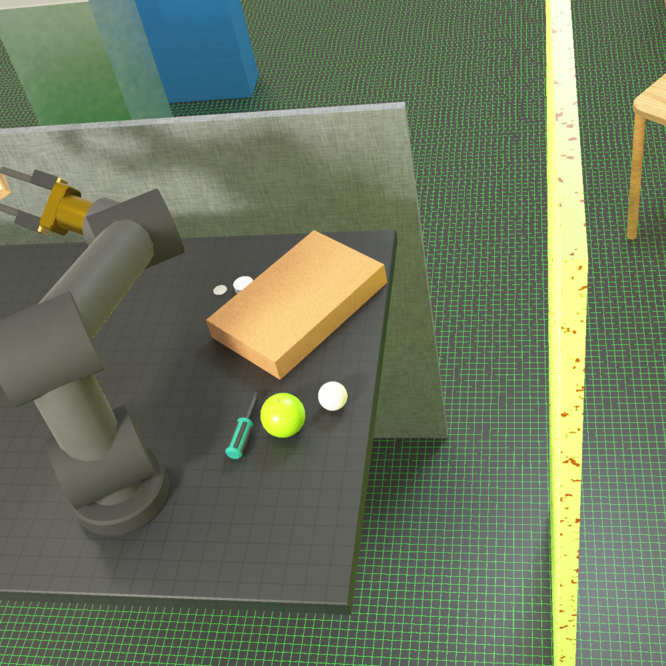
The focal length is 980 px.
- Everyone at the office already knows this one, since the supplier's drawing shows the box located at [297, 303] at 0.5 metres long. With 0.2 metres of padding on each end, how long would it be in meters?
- 0.9 metres
